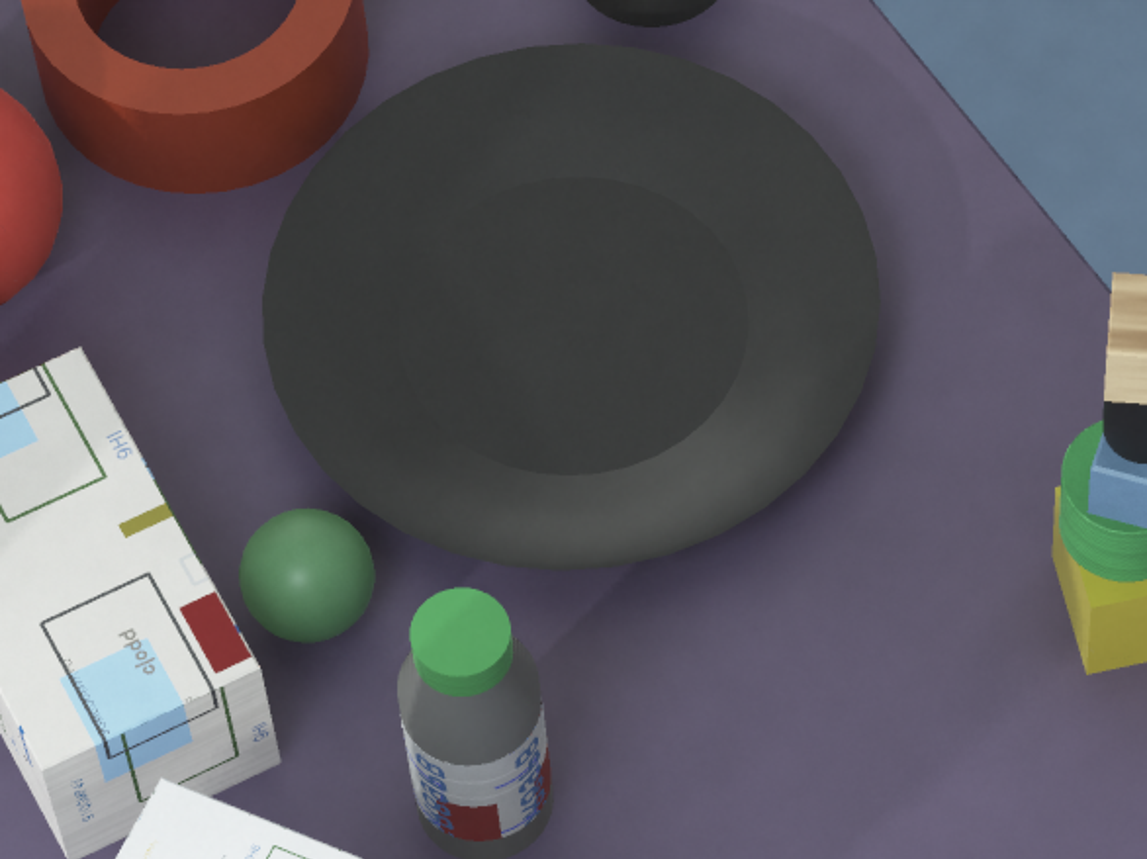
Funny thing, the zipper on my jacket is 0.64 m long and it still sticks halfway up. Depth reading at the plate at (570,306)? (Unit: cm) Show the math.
True span: about 20.1 cm
Edge pixels: (263, 328), (878, 284)
Span in the image = sqrt((878 - 263)^2 + (328 - 284)^2) = 617 px
Focal length: about 5530 px
Distance = focal length * true span / span in the image = 5530 * 20.1 / 617 = 180.2 cm
